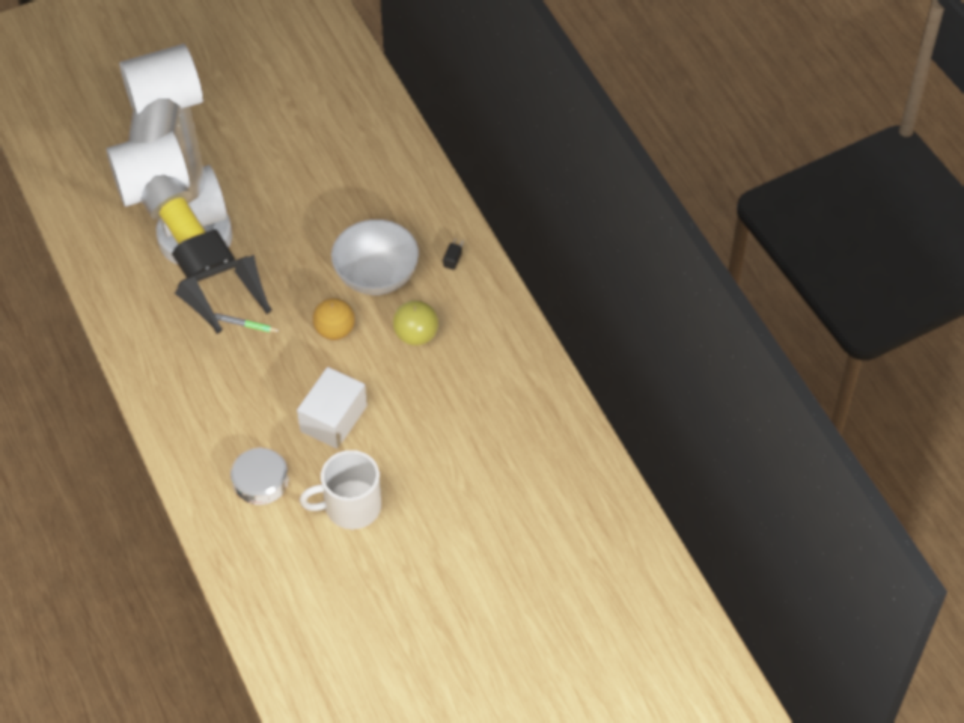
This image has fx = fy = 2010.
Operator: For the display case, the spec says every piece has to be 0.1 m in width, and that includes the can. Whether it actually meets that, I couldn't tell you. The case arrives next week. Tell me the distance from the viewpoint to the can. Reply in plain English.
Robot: Estimated at 3.02 m.
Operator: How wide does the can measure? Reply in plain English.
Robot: Just about 0.08 m.
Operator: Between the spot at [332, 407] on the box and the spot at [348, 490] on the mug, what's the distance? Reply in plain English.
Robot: About 0.13 m, straight-line.
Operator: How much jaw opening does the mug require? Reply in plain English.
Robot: It's about 0.1 m across.
